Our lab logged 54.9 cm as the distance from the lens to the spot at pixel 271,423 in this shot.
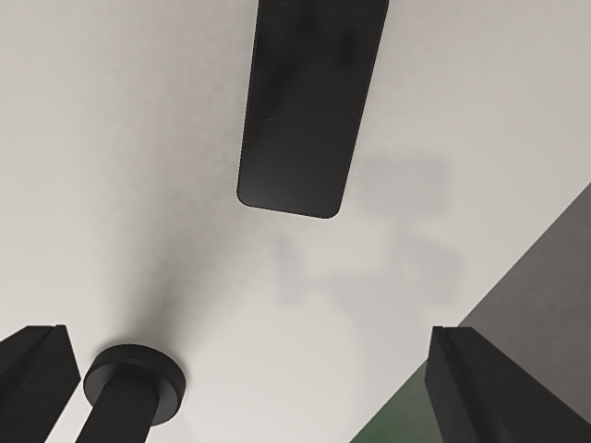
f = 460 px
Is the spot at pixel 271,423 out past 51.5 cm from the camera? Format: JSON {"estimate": true}
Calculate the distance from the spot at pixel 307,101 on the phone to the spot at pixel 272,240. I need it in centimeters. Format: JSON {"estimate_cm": 13.6}
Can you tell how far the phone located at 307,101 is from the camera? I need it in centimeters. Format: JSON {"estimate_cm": 35.7}
